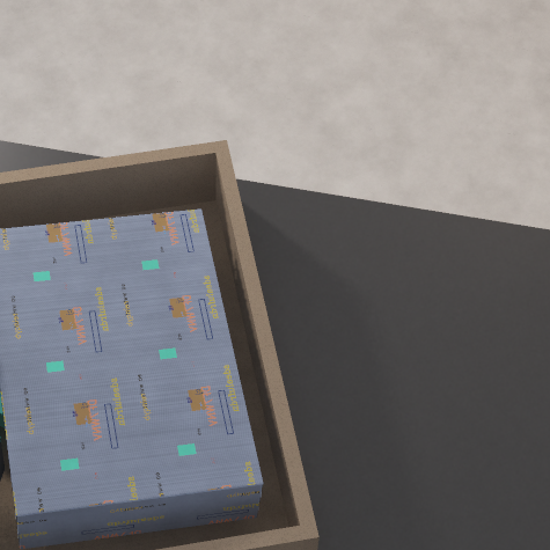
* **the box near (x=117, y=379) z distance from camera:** 1219 mm.
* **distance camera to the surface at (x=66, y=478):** 1159 mm.
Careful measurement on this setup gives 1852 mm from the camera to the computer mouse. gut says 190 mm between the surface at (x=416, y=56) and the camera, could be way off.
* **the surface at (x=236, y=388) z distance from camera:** 1225 mm.
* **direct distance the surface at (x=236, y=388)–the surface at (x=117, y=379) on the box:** 98 mm.
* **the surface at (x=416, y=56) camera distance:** 2685 mm.
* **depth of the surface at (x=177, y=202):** 1417 mm.
